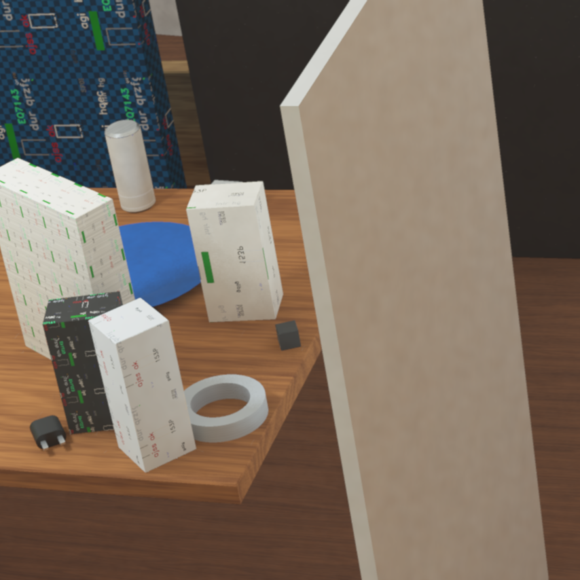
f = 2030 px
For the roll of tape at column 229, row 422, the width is 10 centimeters.
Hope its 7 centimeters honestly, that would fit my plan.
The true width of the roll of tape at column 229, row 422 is 10 centimeters.
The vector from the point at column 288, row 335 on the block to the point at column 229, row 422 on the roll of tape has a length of 20 centimeters.
